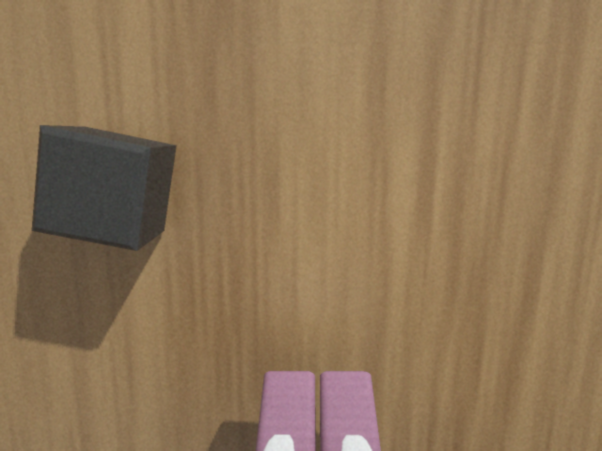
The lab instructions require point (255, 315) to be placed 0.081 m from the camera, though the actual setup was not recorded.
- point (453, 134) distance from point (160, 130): 0.061 m
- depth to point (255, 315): 0.098 m
